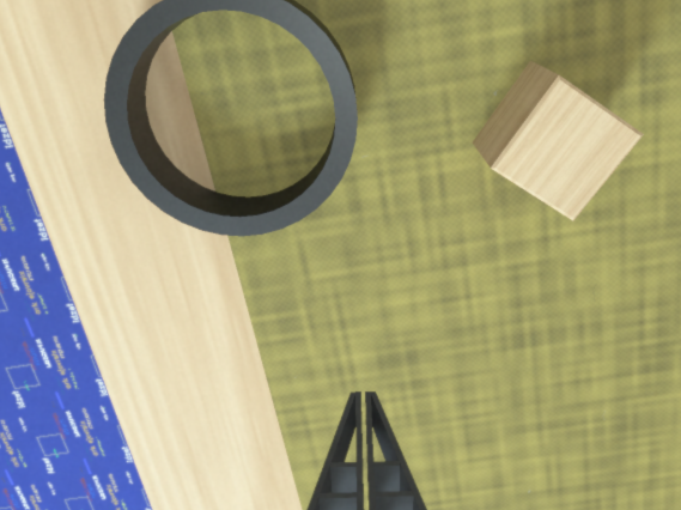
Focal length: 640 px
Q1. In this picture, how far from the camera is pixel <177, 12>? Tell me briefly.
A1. In camera coordinates, pixel <177, 12> has a depth of 8.7 inches.

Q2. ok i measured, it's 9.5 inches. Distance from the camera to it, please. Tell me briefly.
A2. Along the camera's viewing axis, pixel <177, 12> is 9.5 inches out.

